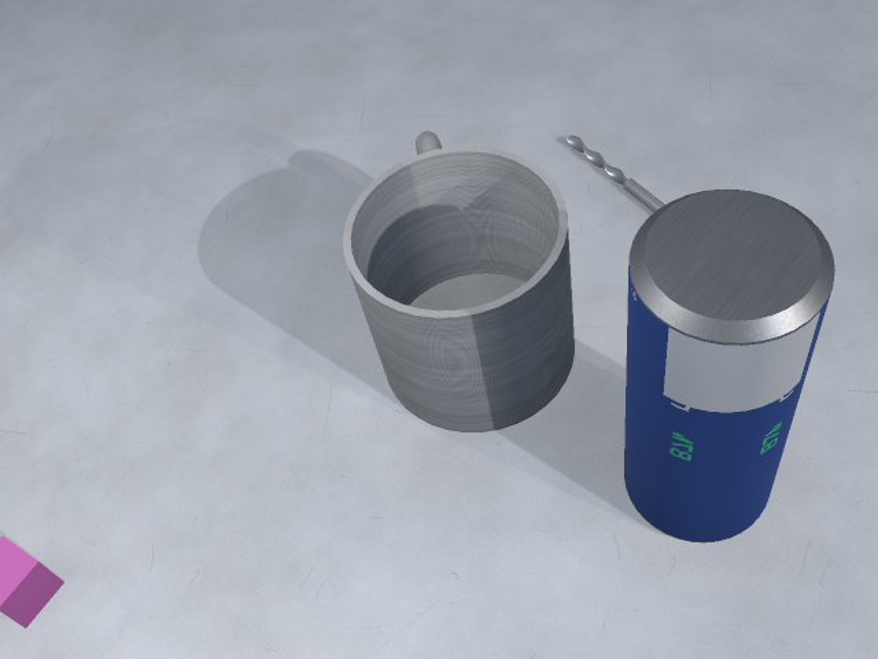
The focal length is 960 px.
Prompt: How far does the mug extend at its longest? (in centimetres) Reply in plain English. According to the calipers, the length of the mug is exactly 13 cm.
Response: The true length of the mug, not its pixel size, is 13cm.

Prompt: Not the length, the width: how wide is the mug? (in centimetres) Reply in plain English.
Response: The physical width of the mug comes out to 9cm.

